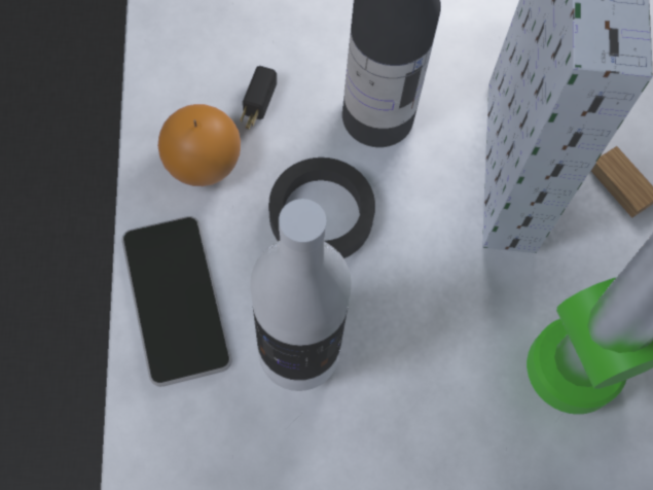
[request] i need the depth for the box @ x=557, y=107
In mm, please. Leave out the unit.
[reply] 659
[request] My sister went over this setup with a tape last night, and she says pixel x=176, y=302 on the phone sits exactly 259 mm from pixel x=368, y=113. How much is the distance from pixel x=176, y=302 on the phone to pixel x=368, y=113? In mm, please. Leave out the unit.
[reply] 259
